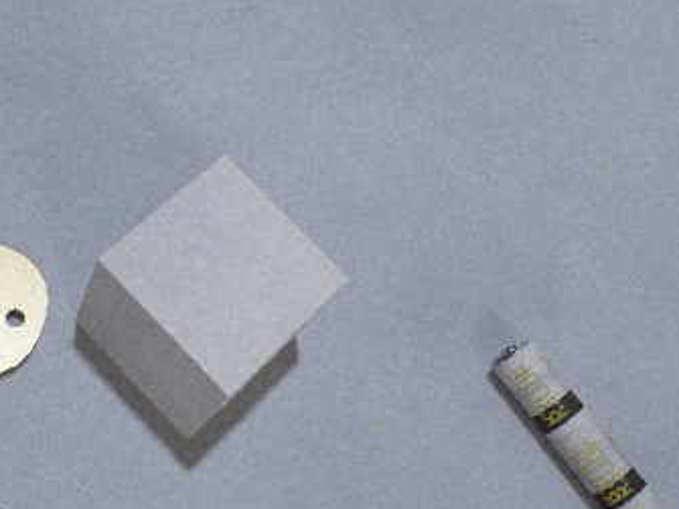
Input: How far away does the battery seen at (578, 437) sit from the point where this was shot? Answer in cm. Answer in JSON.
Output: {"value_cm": 23.2}
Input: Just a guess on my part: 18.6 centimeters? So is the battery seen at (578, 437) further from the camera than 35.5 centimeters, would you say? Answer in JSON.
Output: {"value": false}
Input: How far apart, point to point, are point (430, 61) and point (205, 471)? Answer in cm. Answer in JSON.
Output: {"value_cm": 12.1}
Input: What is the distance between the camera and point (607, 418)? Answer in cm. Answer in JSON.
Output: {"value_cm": 24.8}
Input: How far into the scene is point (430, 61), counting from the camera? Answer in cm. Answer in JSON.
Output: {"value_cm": 27.2}
